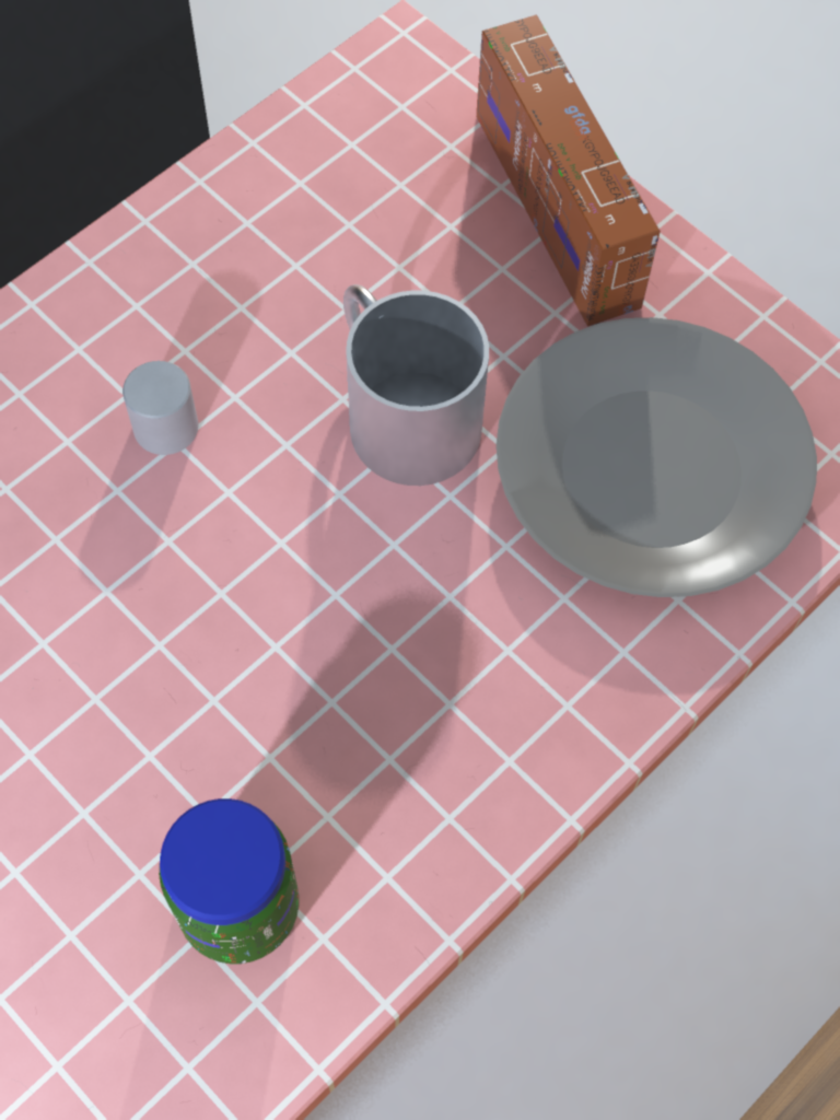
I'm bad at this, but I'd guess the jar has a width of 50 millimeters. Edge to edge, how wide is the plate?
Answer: 198 millimeters
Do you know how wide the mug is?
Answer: 81 millimeters
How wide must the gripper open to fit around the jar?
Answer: 66 millimeters
